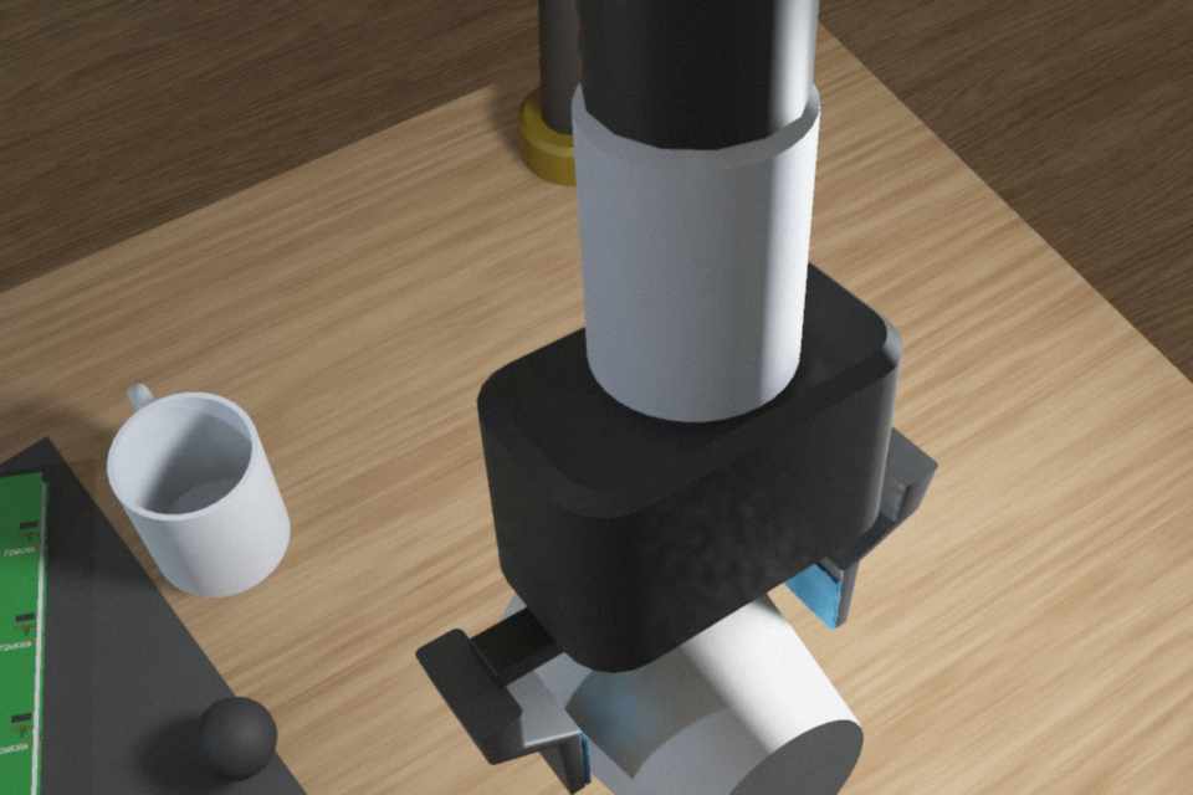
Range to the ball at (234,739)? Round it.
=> 25 inches
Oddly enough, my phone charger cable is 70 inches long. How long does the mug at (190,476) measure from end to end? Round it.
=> 4 inches
